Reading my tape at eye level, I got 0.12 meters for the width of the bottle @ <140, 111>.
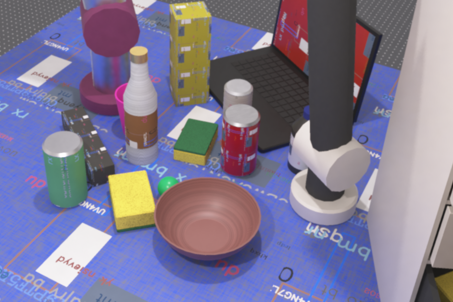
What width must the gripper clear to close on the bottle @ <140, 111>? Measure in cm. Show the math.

True span = 12.0 cm, as given
There's nothing to calculate: the width is 12.0 cm.
